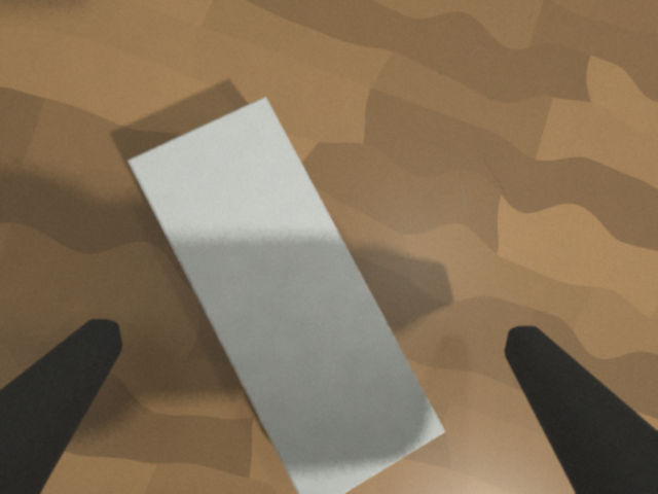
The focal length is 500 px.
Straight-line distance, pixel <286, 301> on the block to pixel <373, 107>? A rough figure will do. I get 7 cm.
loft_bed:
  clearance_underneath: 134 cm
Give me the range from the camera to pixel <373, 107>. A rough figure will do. It's about 15 cm away.
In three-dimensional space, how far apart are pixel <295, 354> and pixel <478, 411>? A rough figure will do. I get 6 cm.
